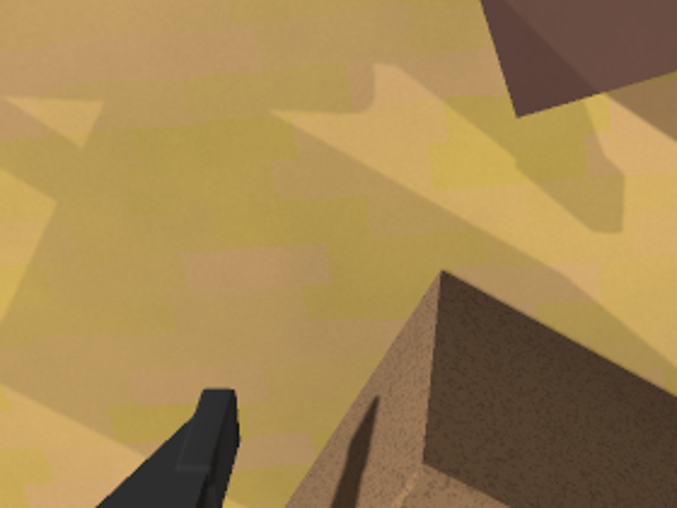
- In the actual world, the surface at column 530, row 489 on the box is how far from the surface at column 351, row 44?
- 8.3 centimetres
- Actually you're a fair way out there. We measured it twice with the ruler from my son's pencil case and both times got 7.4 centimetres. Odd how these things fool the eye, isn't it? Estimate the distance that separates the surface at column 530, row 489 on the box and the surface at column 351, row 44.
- 7.4 centimetres
